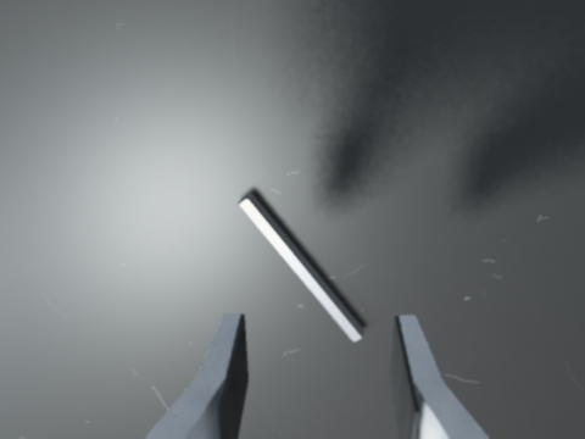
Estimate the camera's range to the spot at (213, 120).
0.172 metres
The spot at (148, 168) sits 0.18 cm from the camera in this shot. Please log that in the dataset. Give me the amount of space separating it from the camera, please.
It looks closer to 0.18 metres, so I'd double-check that 0.18 cm.
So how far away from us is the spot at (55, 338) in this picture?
0.212 metres
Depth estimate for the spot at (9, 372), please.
0.221 metres
